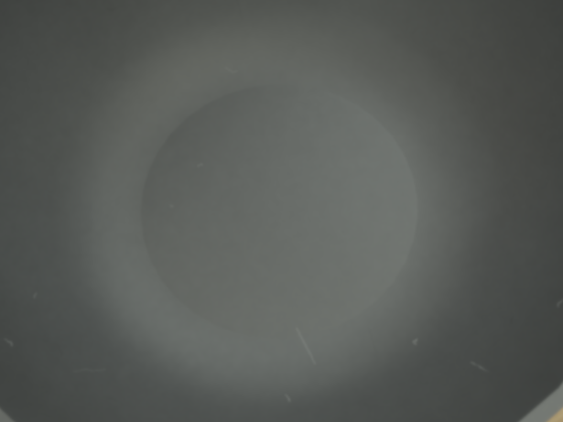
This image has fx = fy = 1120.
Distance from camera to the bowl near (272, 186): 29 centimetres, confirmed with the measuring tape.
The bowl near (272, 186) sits 29 centimetres from the camera.
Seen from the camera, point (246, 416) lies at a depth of 25.8 centimetres.
